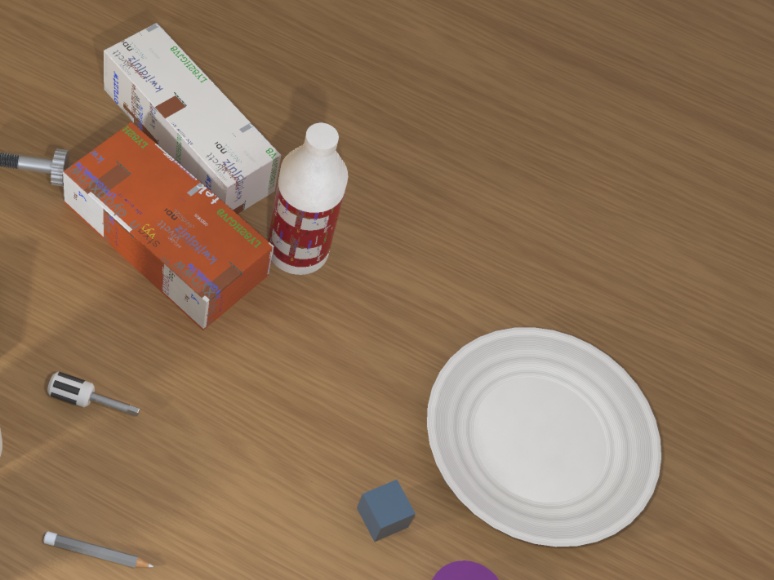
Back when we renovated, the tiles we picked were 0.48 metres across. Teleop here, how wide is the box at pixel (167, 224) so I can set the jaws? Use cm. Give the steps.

Distance: about 132.8 cm
Edges: (129, 262), (201, 184)
Size in the image = sqrt((201 - 129)^2 + (262 - 184)^2) = 106 px
Focal length: about 1330 px
True size = distance * size in the image / focal length = 132.8 * 106 / 1330 = 10.6 cm
